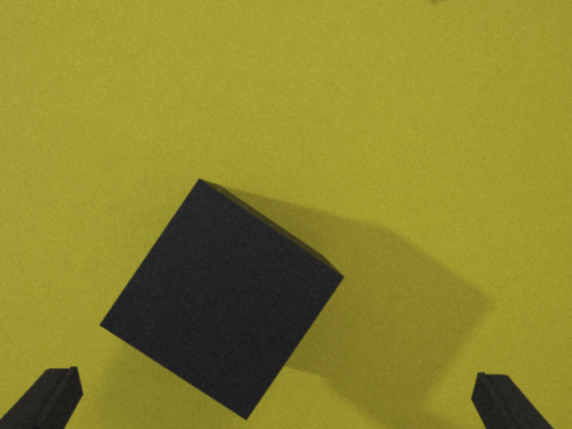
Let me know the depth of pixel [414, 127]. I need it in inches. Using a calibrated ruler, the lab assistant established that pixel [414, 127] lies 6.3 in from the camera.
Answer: 6.3 in
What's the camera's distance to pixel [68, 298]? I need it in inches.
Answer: 6.2 in
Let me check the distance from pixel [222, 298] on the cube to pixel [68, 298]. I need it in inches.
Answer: 3.1 in
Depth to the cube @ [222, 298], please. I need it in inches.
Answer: 4.4 in
